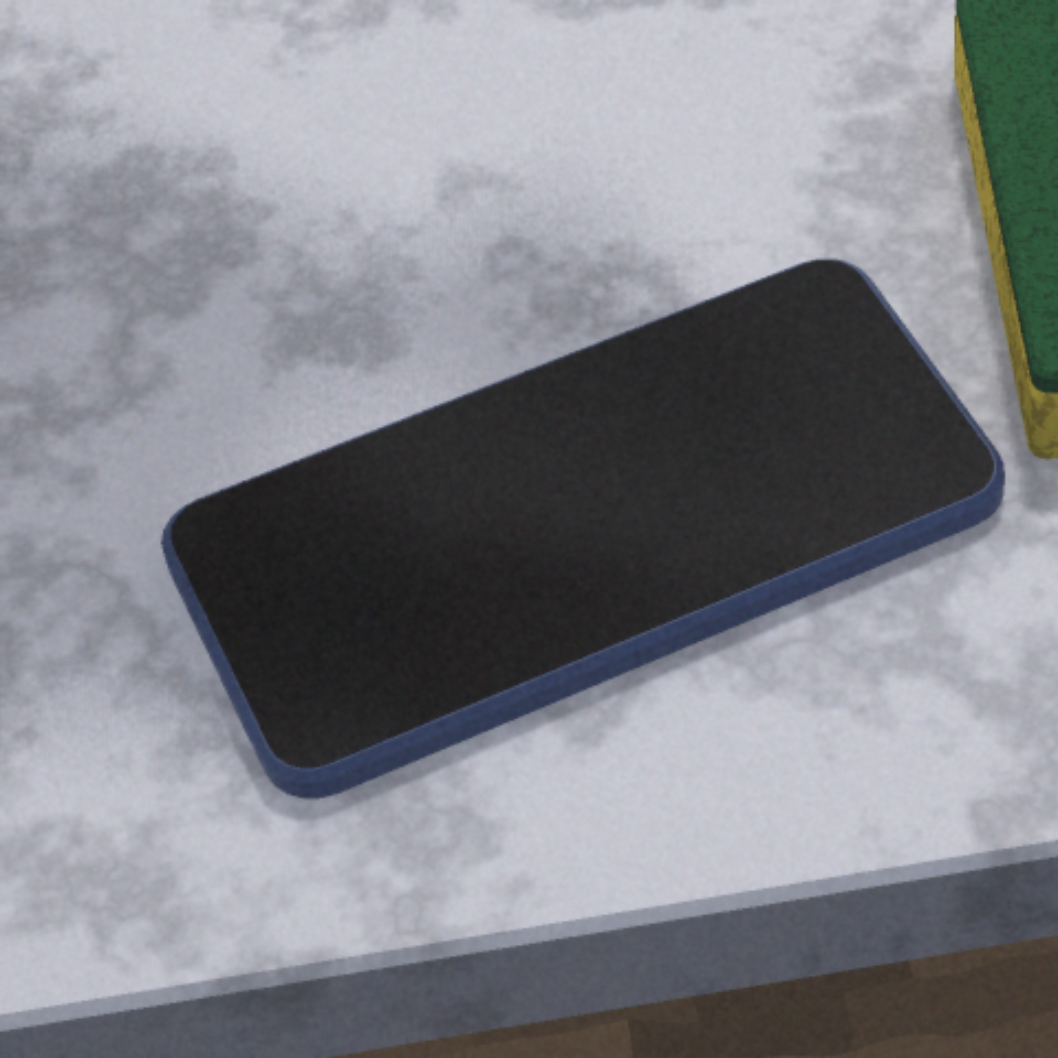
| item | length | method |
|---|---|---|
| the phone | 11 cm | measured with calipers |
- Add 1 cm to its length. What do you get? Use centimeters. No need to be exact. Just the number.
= 12
